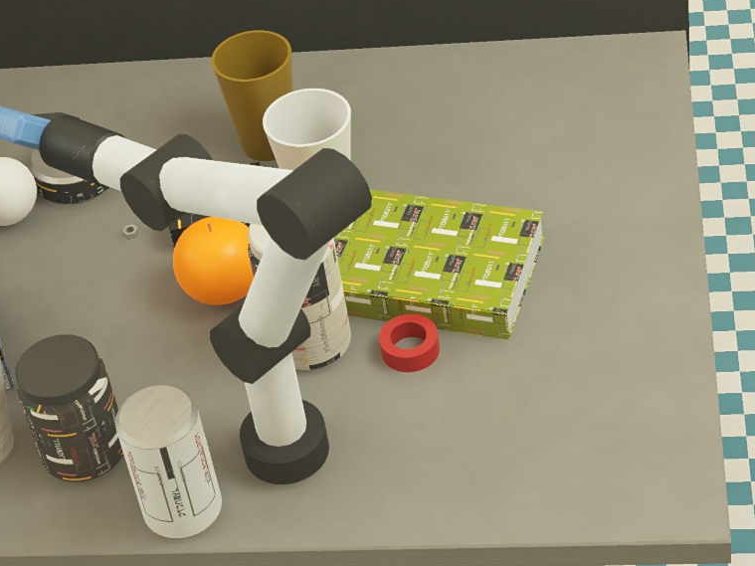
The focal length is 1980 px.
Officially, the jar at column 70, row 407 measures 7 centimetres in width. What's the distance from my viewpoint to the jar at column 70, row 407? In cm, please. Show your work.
Real size ≈ 7.0 cm (your figure)
Endpoints: (28, 422), (113, 394)
Size in the image = √((113 − 28)² + (422 − 394)²) = 89 px
Depth = focal length × real size ÷ size in the image = 1980 × 7.0 ÷ 89 = 155.7 cm
